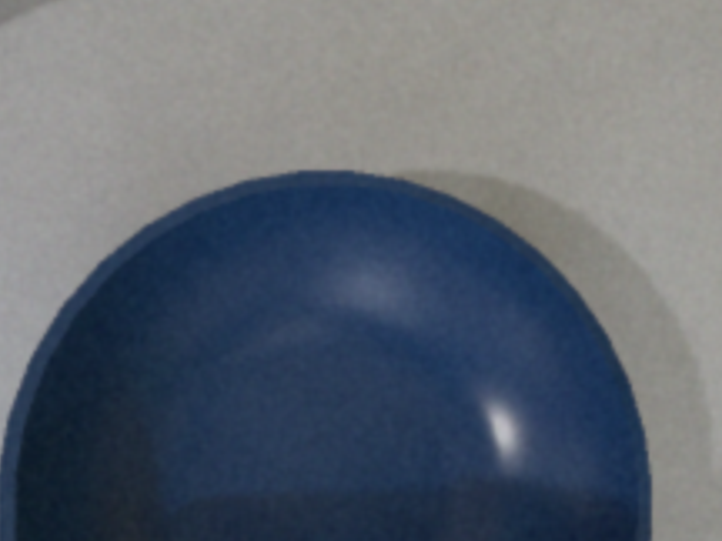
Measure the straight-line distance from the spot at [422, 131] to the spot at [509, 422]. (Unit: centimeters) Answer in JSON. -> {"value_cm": 7.5}
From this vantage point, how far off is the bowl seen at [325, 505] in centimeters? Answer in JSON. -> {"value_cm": 16.7}
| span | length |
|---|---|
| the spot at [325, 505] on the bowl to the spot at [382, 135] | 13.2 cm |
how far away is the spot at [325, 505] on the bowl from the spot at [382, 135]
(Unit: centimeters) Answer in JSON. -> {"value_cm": 13.2}
